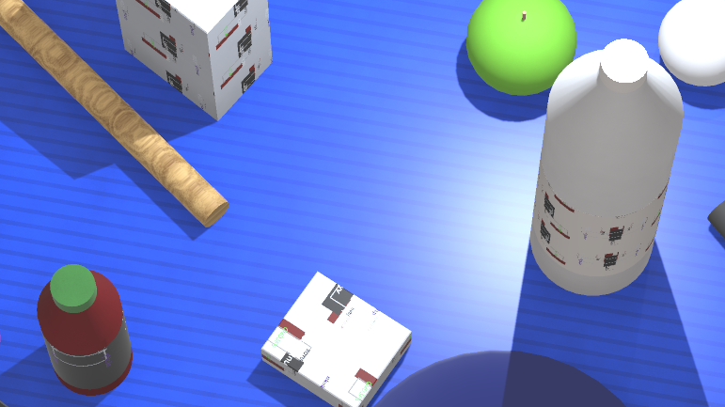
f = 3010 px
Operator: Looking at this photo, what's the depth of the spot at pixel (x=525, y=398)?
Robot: The depth is 2.11m.
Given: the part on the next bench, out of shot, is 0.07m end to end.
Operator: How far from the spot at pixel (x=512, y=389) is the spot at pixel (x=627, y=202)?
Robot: About 0.2m apart.
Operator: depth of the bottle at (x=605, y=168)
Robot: It's about 1.93m away.
